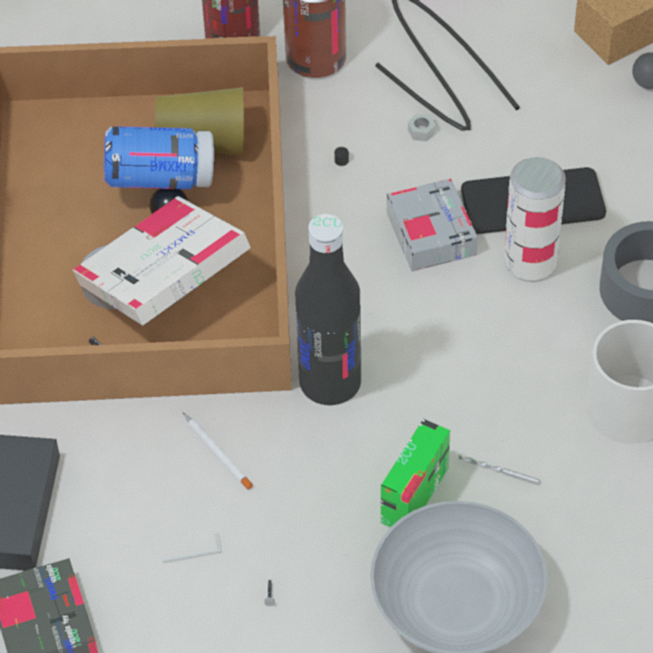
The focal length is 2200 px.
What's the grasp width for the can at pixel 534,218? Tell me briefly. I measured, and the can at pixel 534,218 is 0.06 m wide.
Edge to edge, the can at pixel 534,218 spans 0.06 m.
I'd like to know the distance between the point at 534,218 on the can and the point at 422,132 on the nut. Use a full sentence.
The segment joining the point at 534,218 on the can and the point at 422,132 on the nut has a length of 0.27 m.
